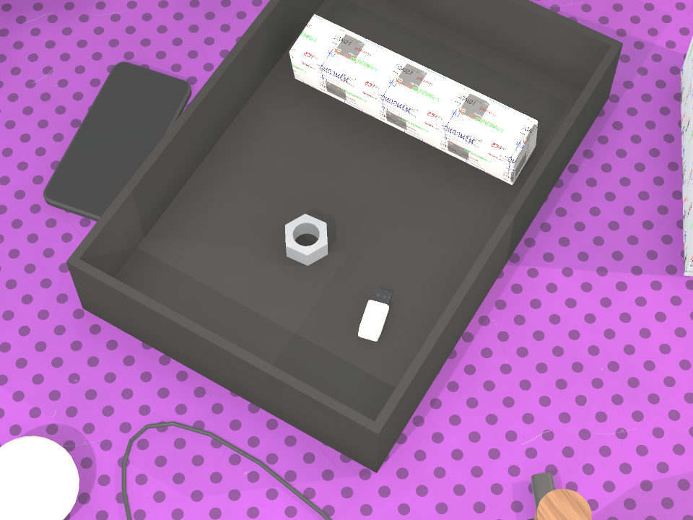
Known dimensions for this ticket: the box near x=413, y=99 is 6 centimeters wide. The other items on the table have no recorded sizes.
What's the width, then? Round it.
6 centimeters

